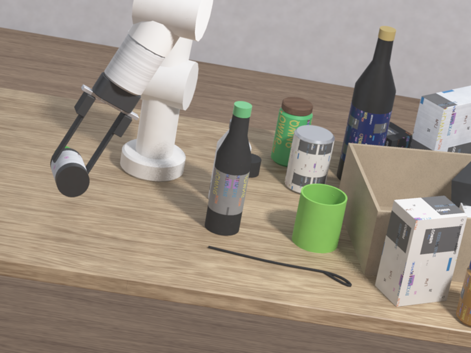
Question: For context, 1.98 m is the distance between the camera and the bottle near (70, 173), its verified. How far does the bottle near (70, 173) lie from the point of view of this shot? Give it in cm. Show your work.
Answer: Distance from the camera = 198.0 cm (given)
So the depth is 198.0 cm.
